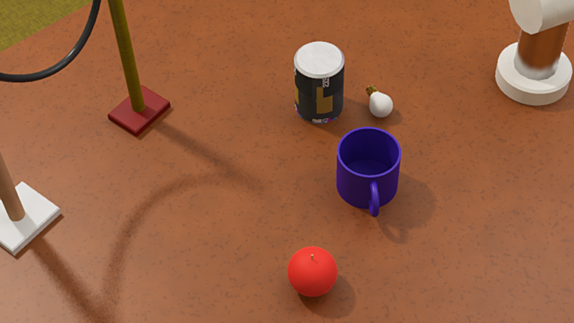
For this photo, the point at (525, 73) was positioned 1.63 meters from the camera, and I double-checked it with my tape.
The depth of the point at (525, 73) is 1.63 meters.
